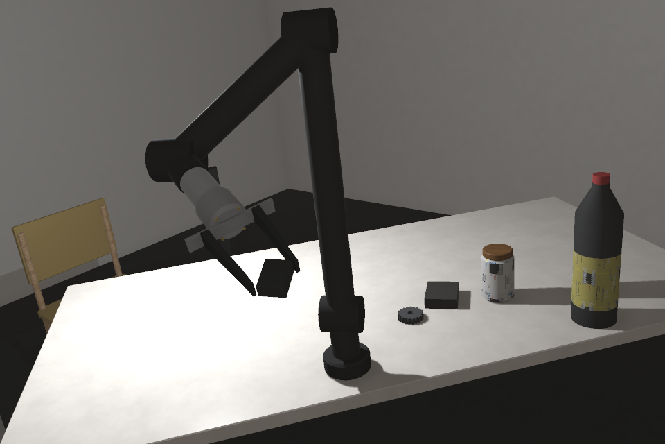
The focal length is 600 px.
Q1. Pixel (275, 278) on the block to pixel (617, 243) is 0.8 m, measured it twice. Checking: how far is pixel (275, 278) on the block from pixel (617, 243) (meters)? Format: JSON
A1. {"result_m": 0.8}

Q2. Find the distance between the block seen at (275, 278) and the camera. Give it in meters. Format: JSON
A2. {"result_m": 0.794}

